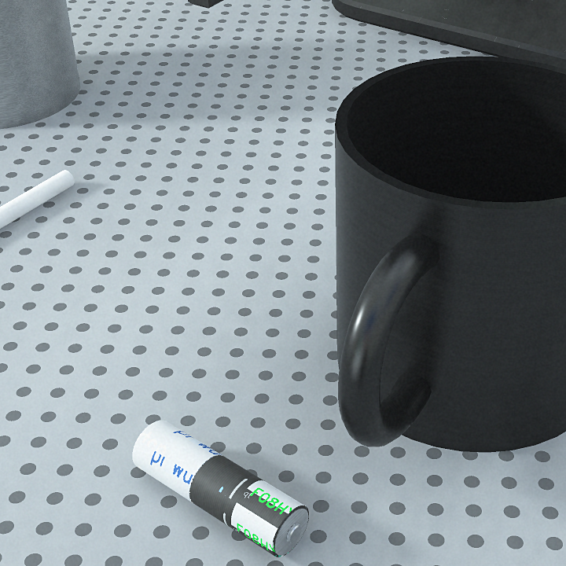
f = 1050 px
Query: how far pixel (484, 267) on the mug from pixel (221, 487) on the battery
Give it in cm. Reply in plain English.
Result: Somewhere around 8.6 cm.
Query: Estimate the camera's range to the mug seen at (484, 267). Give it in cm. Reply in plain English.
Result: About 25.5 cm.
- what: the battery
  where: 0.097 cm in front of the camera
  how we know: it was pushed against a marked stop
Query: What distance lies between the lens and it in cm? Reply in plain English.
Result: 0.097 cm can't be right. It looks like about 26.5 cm.
